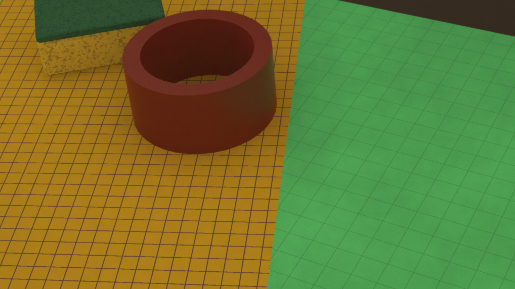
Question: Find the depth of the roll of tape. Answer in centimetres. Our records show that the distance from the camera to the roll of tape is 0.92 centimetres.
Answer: I think there's been a mix-up: it looks like 63.6 centimetres, not 0.92 centimetres.

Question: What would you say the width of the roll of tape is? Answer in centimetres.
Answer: 9.6 centimetres

